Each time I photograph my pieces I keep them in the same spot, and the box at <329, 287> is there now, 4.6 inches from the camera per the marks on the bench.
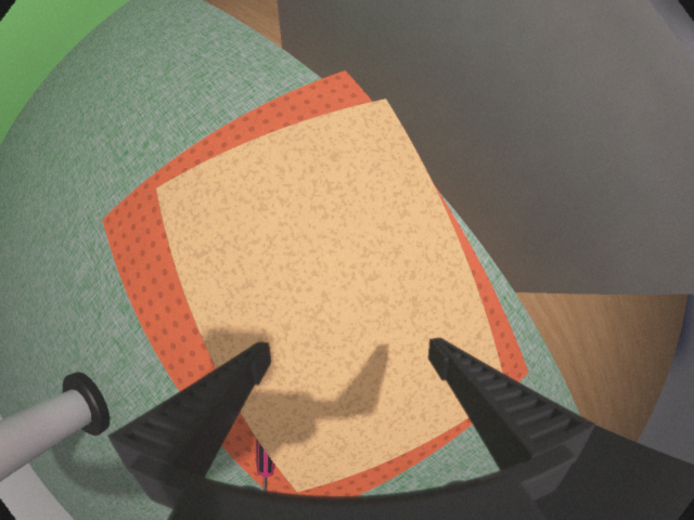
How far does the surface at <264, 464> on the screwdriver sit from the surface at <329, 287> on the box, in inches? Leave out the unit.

6

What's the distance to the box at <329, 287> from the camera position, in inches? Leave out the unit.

4.6

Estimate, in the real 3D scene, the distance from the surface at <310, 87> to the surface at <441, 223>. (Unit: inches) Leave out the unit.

6.4

